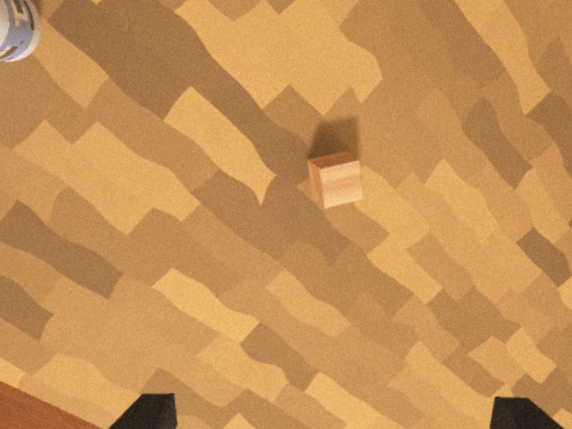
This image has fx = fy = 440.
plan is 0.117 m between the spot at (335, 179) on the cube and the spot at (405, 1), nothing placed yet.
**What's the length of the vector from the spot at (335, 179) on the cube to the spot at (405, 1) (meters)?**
From the spot at (335, 179) on the cube to the spot at (405, 1) it is 0.133 m.

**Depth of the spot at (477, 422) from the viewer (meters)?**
Measured from the camera, the spot at (477, 422) is 0.464 m away.

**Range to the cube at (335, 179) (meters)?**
The camera sees the cube at (335, 179) at a depth of 0.299 m.

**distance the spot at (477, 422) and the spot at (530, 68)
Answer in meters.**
The spot at (477, 422) and the spot at (530, 68) are 0.361 m apart.

